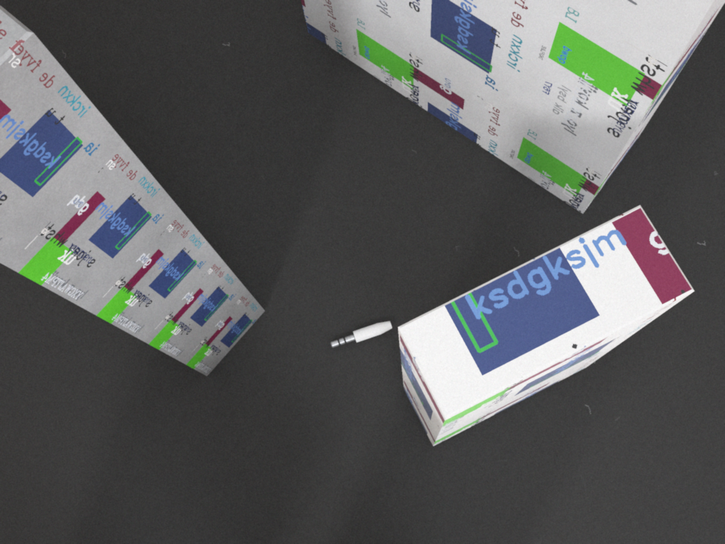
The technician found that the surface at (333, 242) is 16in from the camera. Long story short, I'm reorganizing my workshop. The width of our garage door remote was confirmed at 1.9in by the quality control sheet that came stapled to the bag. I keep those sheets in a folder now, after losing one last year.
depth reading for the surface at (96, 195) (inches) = 8.3
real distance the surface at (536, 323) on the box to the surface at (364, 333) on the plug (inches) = 6.4
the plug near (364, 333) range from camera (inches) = 15.3
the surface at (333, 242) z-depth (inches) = 16
